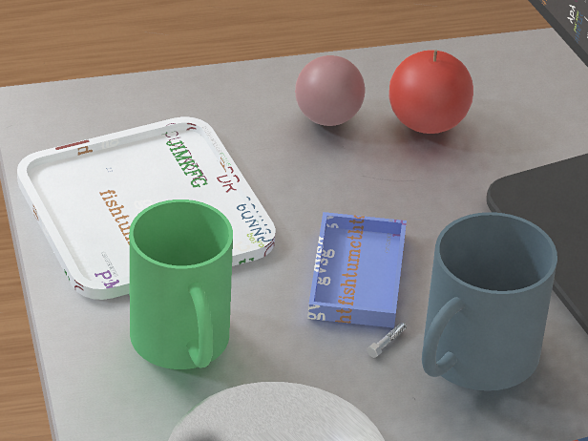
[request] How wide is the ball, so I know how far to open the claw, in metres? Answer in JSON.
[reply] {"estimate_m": 0.06}
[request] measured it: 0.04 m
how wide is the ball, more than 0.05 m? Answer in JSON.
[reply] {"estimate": false}
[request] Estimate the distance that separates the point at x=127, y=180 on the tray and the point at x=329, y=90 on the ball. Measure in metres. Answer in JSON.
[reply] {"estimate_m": 0.13}
